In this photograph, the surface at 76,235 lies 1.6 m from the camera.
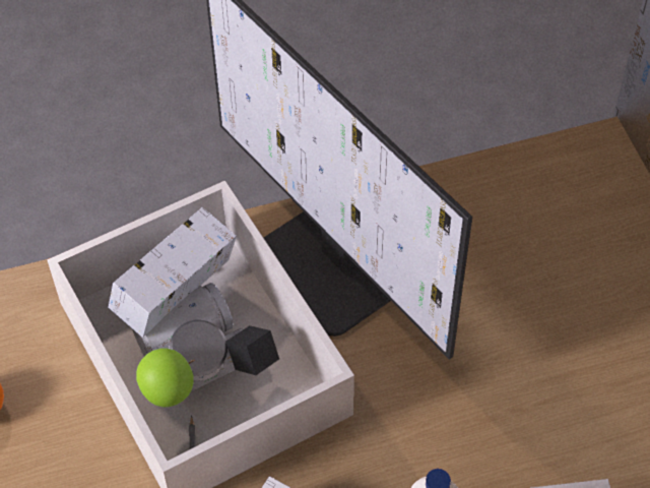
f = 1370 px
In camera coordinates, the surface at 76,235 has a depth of 1.6 m.
